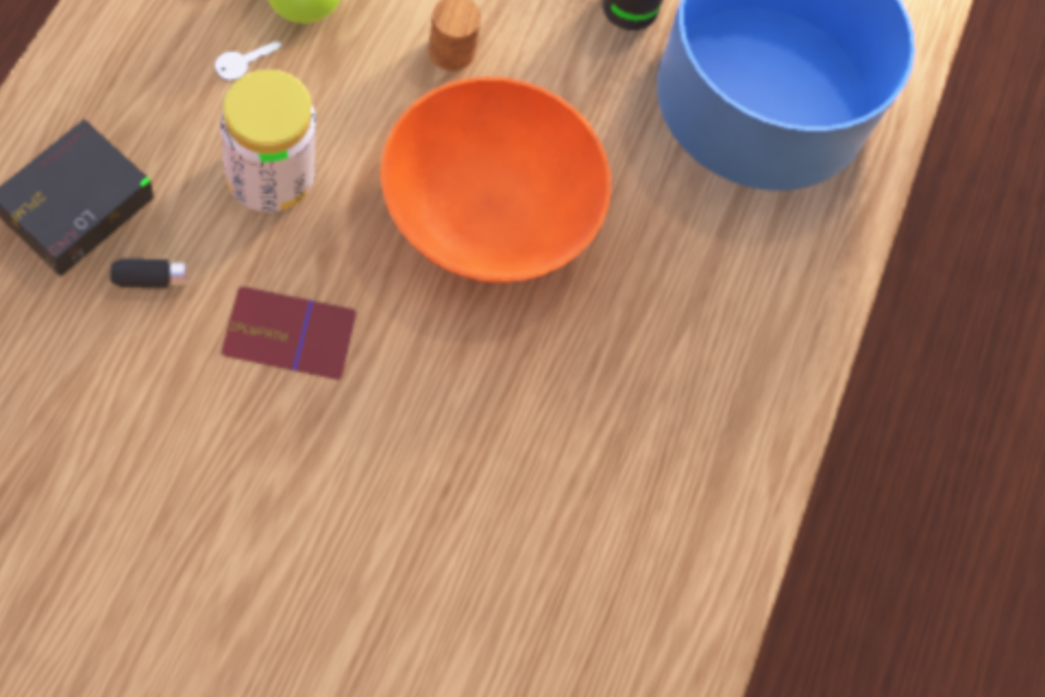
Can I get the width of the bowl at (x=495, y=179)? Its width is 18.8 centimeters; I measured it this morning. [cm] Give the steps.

Physical span = 18.8 cm (given)
There's nothing to calculate: the width is 18.8 cm.
